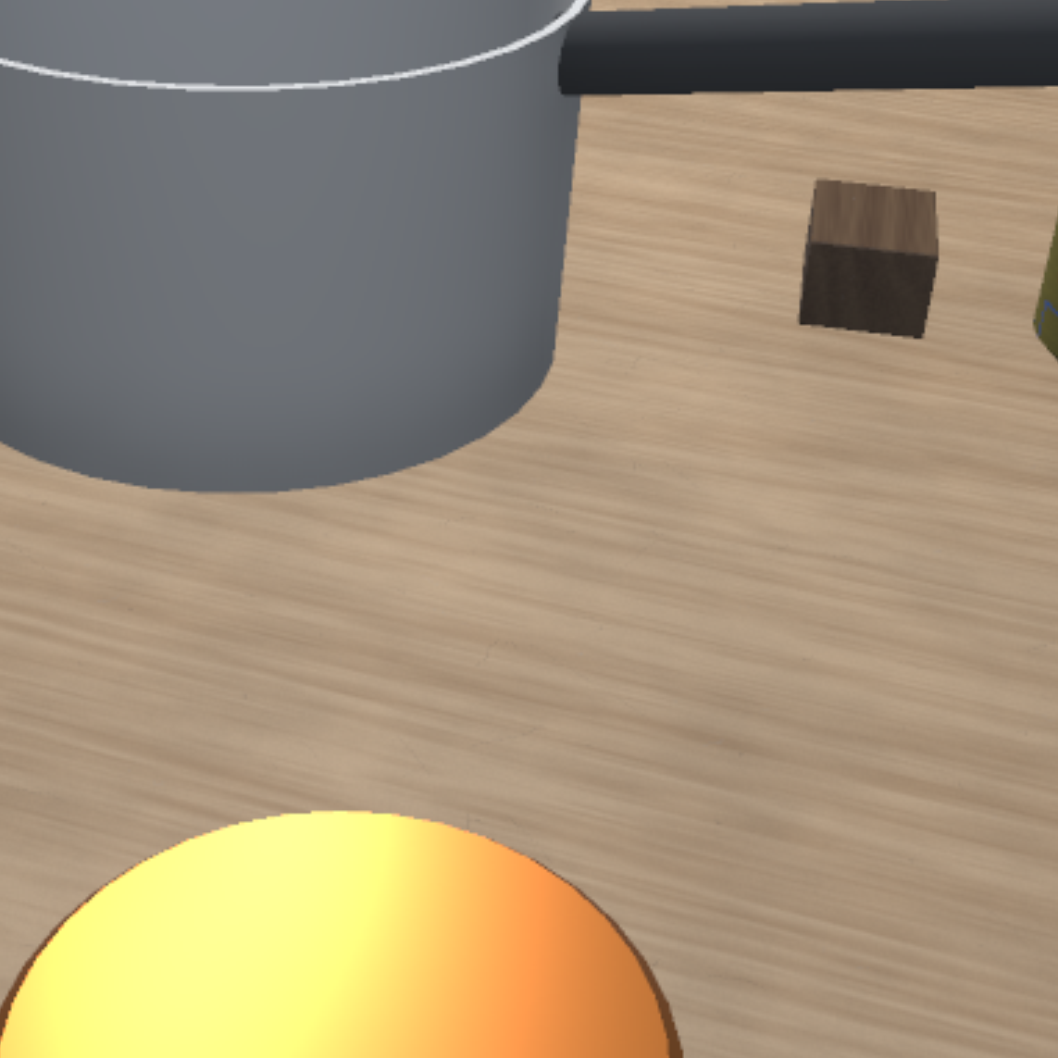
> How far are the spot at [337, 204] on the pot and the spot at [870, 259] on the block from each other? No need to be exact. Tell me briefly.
It's about 20 centimetres.
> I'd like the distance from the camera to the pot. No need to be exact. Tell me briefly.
Estimated at 45 centimetres.
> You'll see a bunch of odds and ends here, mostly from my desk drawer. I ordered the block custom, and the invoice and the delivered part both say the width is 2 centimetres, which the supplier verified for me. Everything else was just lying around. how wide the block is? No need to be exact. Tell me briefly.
2 centimetres
